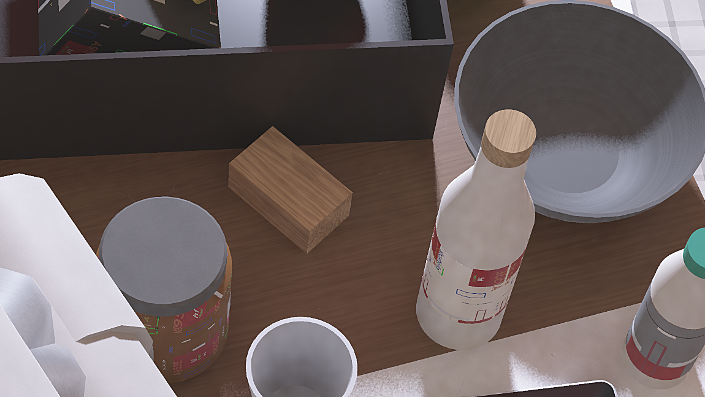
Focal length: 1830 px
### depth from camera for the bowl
1357 millimeters

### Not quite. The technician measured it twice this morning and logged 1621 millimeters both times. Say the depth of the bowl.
1621 millimeters

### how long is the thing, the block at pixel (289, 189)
100 millimeters

